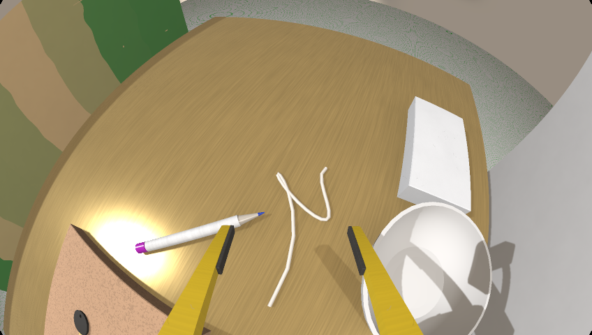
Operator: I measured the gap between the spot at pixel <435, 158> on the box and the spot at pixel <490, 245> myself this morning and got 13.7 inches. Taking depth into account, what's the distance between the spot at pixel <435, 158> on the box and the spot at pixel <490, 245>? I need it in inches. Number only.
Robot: 13.7
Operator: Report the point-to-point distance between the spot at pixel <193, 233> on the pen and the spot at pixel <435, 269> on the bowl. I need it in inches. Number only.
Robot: 7.2
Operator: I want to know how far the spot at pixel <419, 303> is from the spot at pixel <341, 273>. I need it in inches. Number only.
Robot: 2.6
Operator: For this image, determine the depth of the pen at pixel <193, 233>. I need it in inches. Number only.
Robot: 5.3
